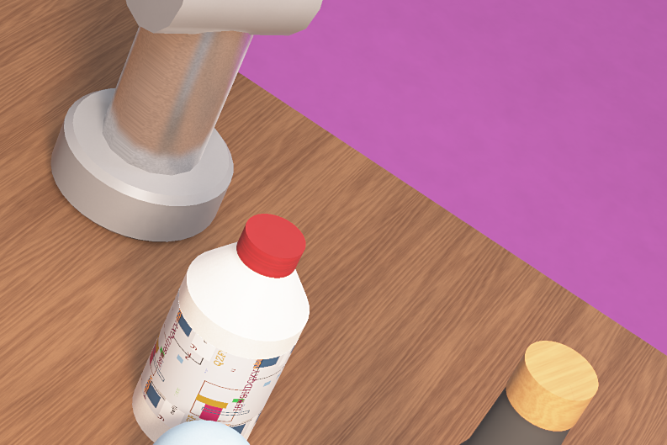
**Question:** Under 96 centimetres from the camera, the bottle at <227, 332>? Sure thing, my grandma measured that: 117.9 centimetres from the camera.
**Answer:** No

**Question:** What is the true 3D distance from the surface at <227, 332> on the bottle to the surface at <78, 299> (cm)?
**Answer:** ~19.1 centimetres

